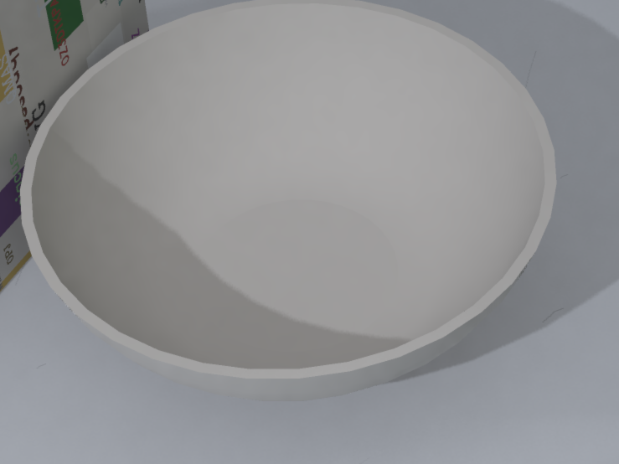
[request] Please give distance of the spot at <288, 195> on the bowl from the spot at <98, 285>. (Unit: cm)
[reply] 7 cm
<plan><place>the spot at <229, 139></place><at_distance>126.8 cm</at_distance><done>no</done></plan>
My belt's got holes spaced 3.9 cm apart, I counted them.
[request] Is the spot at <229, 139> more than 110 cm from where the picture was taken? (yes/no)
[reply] no
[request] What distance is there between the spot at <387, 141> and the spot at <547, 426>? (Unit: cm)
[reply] 10.4 cm
